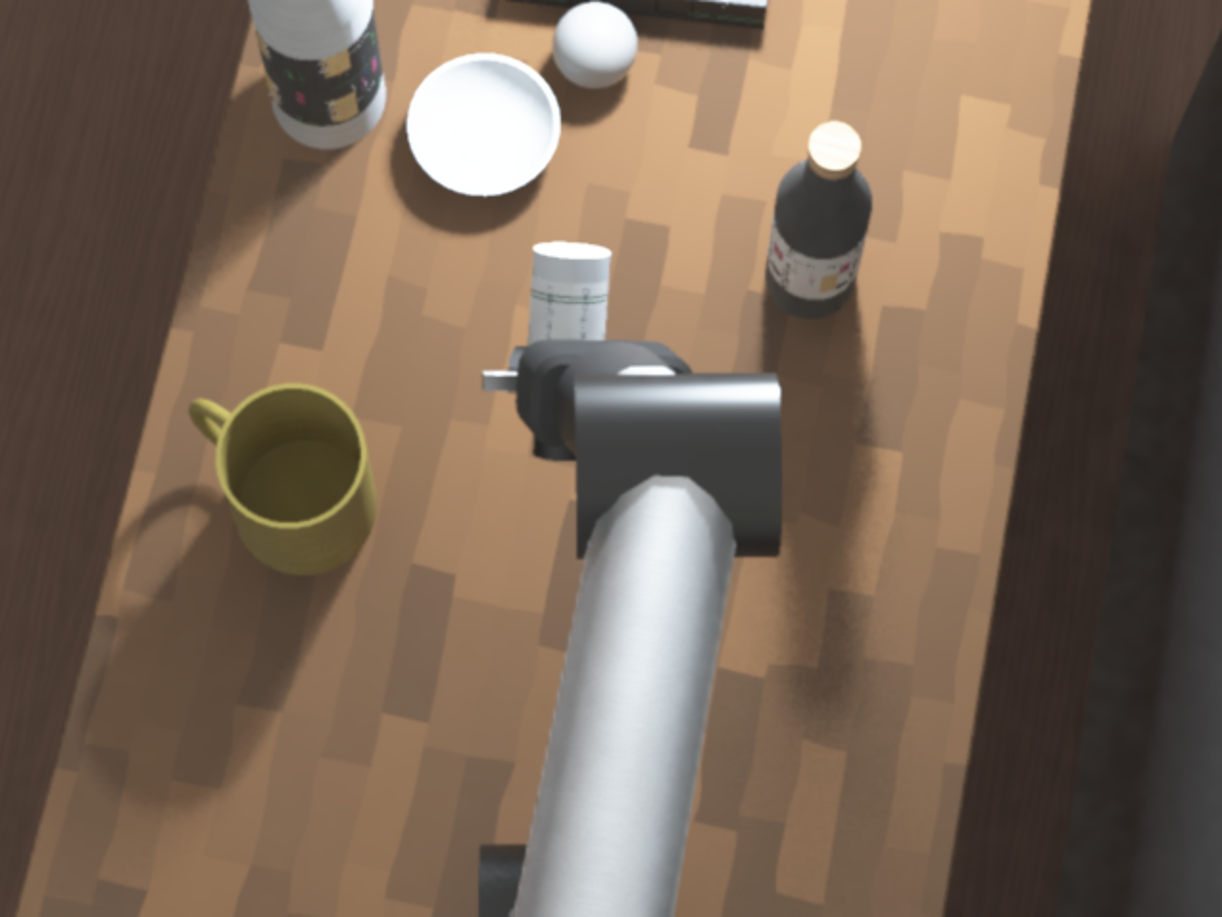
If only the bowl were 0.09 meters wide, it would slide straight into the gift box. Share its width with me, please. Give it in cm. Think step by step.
Distance ≈ 218.4 cm
Endpoints: (432, 175), (534, 73)
Apparent size = √((534 - 432)² + (175 - 73)²) = 144 px
Focal length ≈ 3290 px
Actual size = distance · apparent size / focal length = 218.4 · 144 / 3290 = 9.6 cm
